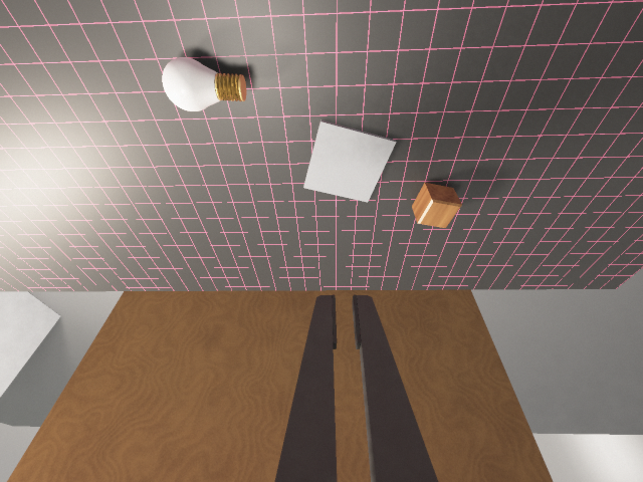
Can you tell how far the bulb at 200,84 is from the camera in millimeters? 149
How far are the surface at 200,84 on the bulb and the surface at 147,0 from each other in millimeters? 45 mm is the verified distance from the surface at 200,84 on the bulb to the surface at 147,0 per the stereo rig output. 45
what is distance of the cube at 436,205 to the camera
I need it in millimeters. 195
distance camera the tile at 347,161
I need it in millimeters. 195
